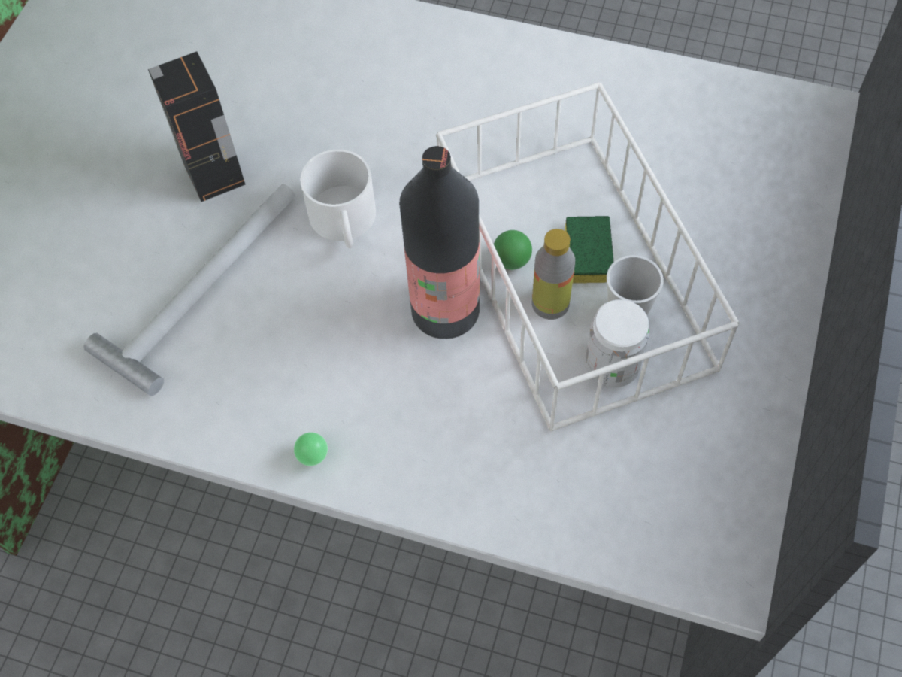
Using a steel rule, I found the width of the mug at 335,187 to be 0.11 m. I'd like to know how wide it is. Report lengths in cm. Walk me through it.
Physical size = 11.0 cm, as given
No estimate is needed, so the answer is 11.0 cm.
